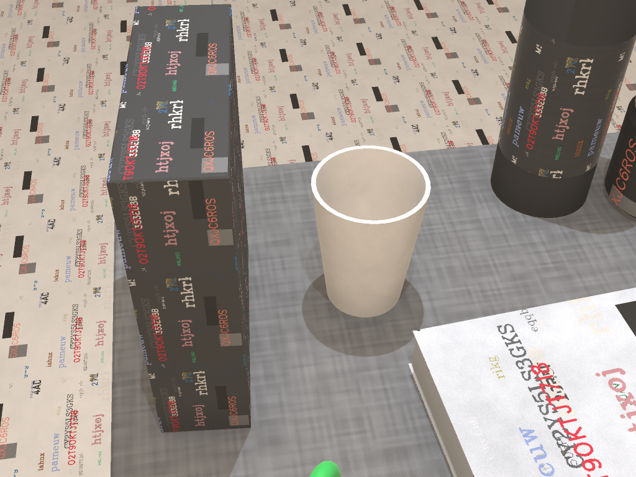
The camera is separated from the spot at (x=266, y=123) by 1779 millimeters.
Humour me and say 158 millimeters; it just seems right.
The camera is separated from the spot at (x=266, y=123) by 1779 millimeters.
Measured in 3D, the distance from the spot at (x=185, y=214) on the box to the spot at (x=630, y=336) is 295 millimeters.
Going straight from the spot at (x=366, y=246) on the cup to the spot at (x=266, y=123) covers 1295 millimeters.
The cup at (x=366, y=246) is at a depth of 515 millimeters.
